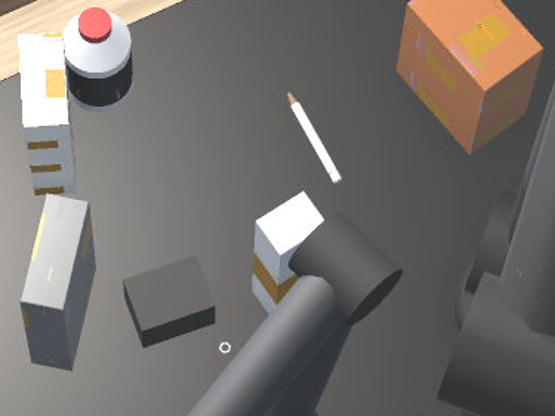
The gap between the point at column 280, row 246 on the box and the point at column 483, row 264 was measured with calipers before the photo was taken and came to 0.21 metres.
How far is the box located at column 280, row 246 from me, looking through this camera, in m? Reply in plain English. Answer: Depth: 2.88 metres.
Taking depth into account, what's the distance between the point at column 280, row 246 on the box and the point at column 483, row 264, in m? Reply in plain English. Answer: That's given as 0.21 metres.
